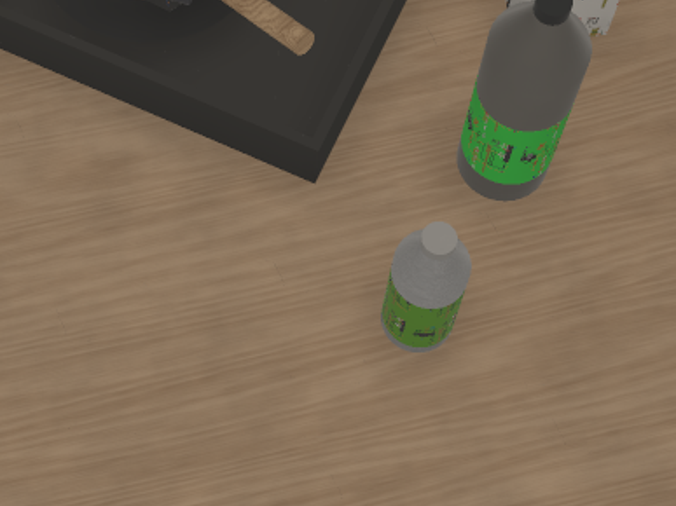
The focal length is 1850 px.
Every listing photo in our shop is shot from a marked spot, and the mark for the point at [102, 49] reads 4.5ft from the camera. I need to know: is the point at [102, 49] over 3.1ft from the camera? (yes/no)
yes
